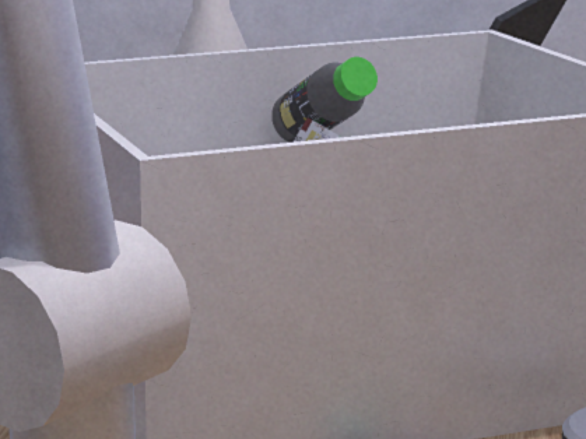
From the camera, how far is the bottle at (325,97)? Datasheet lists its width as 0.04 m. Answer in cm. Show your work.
Physical size = 4.0 cm (as stated)
Edge pixels: (309, 75), (340, 122)
Apparent size = √((340 − 309)² + (122 − 75)²) = 56 px
Focal length ≈ 1650 px
Depth = focal length × physical size ÷ apparent size = 1650 × 4.0 ÷ 56 = 117.9 cm
